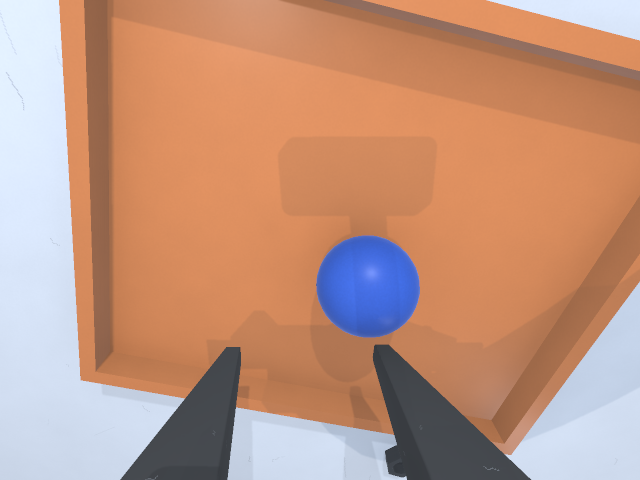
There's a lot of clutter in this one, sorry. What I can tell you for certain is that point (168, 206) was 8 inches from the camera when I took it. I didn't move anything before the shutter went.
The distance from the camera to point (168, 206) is 8 inches.
